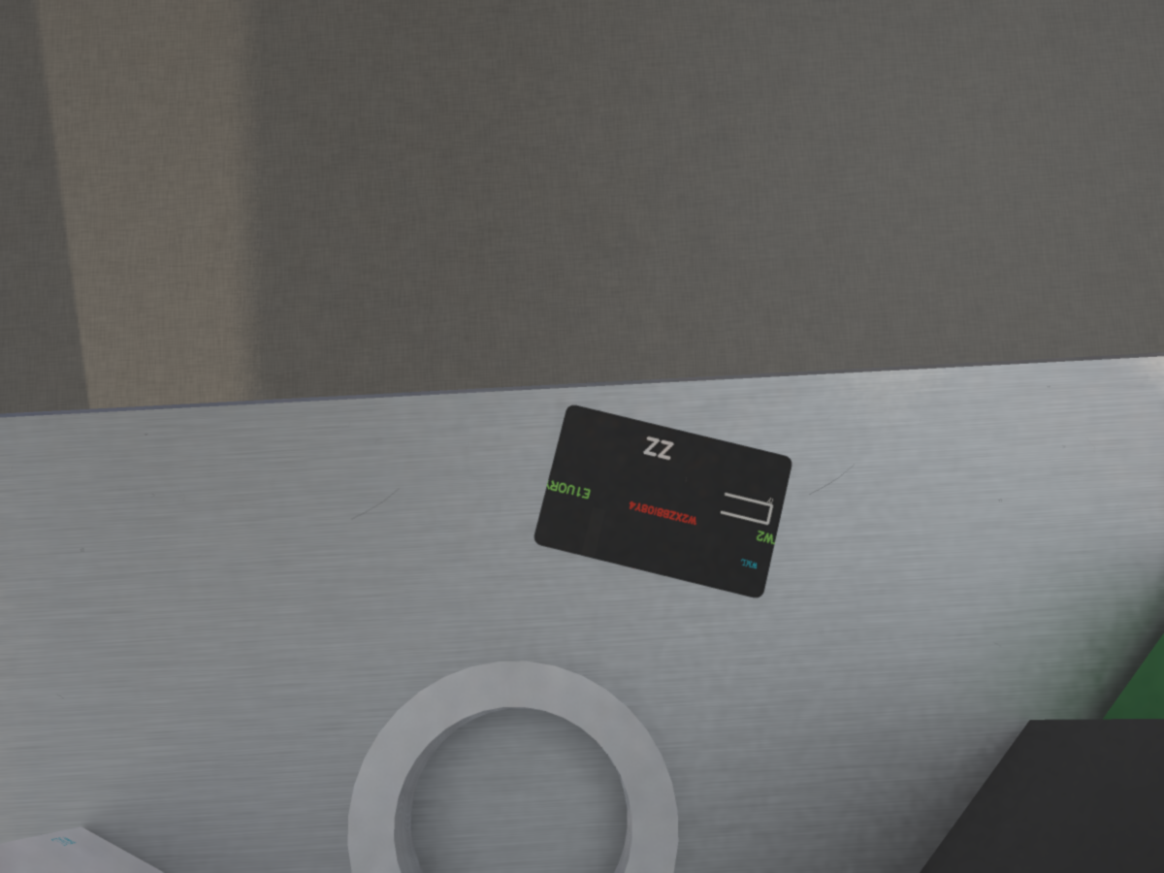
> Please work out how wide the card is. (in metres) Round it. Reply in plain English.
About 0.05m across.
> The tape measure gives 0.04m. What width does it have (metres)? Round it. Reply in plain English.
0.04m wide.
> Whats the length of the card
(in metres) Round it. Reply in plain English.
0.06m end to end.
